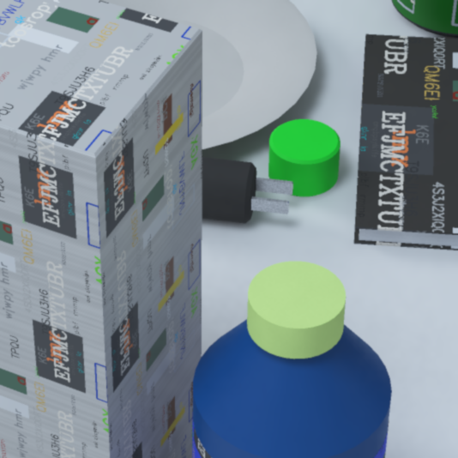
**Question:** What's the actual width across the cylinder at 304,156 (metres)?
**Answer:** approximately 0.03 metres

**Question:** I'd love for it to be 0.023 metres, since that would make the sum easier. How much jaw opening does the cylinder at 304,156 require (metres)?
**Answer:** approximately 0.03 metres

